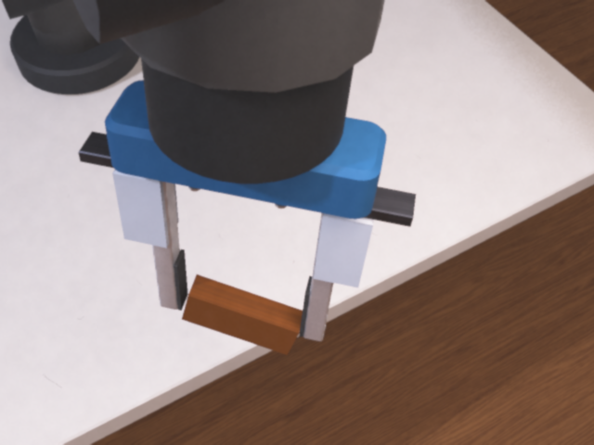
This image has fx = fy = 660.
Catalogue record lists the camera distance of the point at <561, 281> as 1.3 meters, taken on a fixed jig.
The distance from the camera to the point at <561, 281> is 1.3 meters.
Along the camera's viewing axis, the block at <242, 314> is 0.314 meters out.
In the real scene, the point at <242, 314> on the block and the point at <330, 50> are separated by 0.167 meters, point to point.
